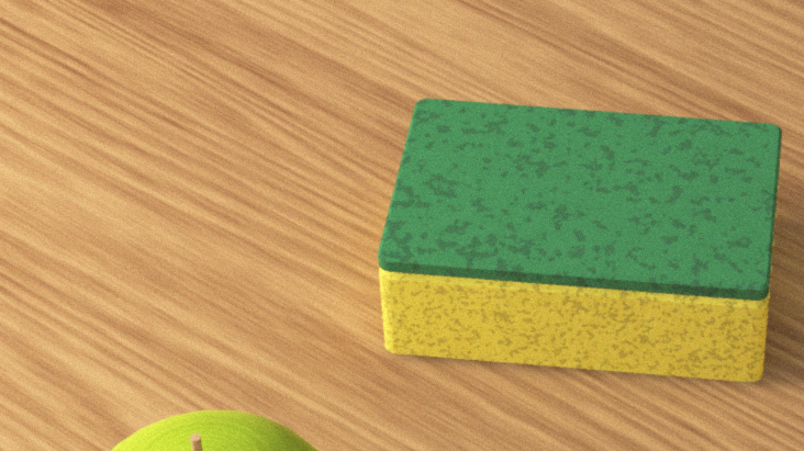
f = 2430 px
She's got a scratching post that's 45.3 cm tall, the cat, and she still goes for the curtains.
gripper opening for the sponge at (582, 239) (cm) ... 11.2
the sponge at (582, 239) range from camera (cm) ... 70
